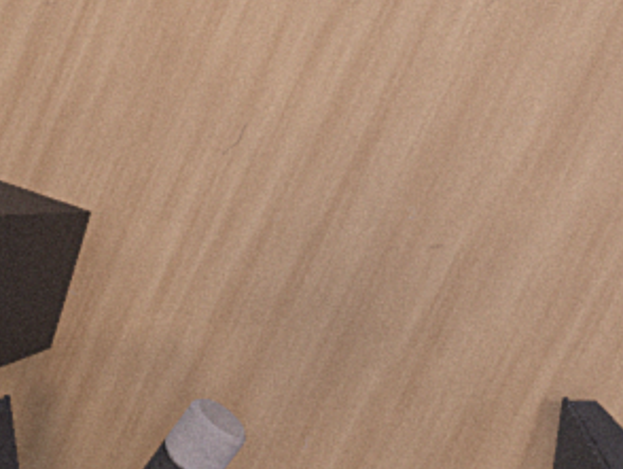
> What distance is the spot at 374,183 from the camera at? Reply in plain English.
The distance from the camera to the spot at 374,183 is 16.3 cm.
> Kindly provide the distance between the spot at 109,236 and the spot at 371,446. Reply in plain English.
In the real scene, the spot at 109,236 and the spot at 371,446 are separated by 6.8 cm, point to point.
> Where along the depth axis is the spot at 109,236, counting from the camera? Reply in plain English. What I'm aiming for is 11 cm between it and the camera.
Along the camera's viewing axis, the spot at 109,236 is 17.2 cm out.
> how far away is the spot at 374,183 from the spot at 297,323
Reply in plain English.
The segment joining the spot at 297,323 and the spot at 374,183 has a length of 3.2 cm.
